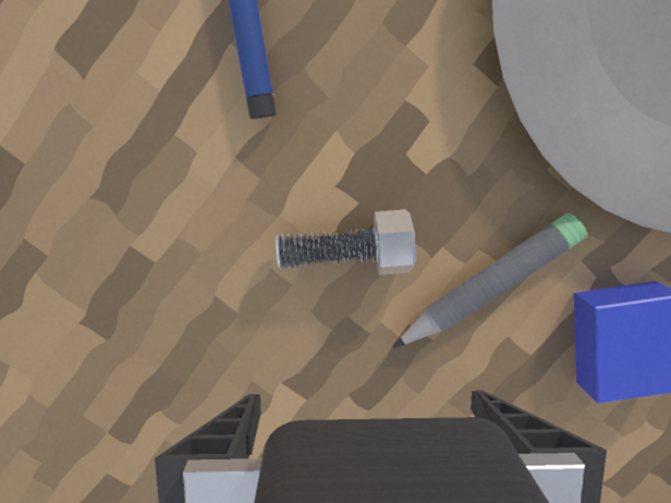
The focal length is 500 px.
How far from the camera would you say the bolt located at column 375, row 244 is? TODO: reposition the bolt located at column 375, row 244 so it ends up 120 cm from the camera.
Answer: 27 cm
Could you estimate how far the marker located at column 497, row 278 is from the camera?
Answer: 28.3 cm
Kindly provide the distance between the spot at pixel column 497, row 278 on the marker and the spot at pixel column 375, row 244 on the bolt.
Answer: 7.3 cm
